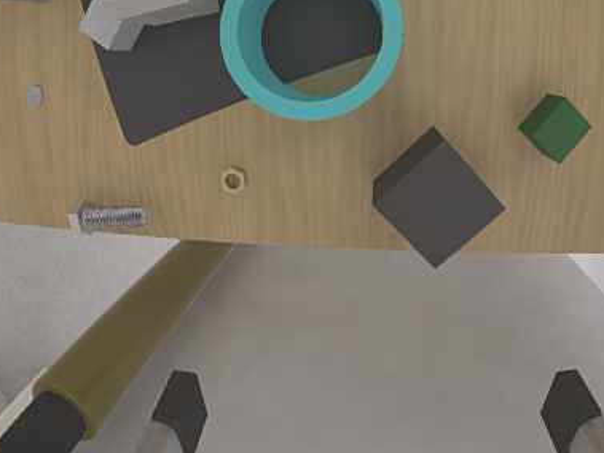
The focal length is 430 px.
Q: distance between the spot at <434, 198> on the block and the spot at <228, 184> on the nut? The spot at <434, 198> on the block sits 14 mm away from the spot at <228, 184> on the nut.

I think there's been a mix-up: it looks like 13.7cm, not 14 mm.

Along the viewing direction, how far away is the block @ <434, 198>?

21.6cm

